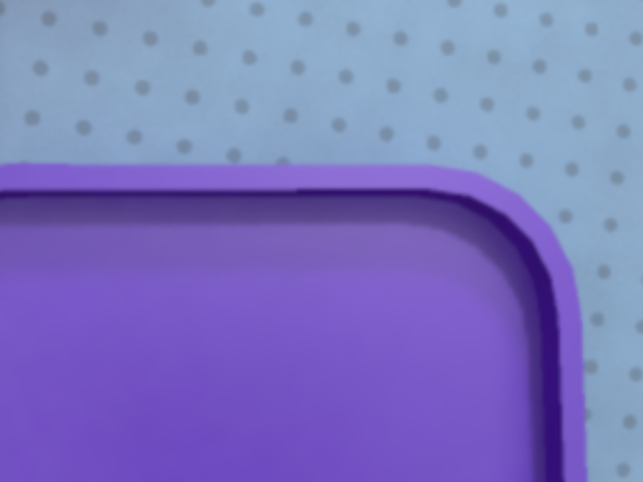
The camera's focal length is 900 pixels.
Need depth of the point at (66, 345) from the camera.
181mm

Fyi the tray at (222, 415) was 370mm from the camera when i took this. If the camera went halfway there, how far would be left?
185mm

